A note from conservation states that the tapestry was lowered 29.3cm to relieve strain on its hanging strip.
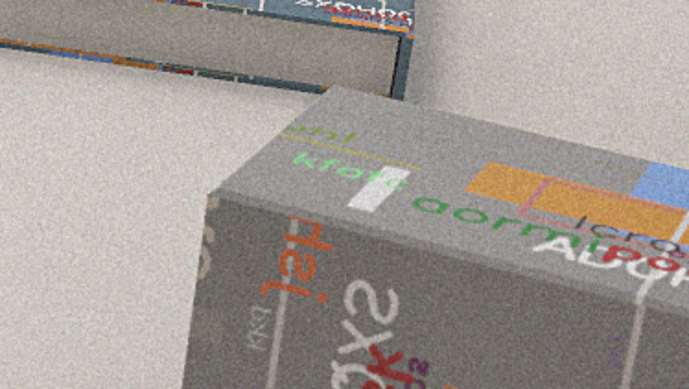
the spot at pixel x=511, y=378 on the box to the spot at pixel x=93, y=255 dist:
11.1cm
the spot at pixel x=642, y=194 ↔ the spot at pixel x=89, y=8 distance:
17.5cm
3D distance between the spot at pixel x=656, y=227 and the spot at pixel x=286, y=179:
4.3cm
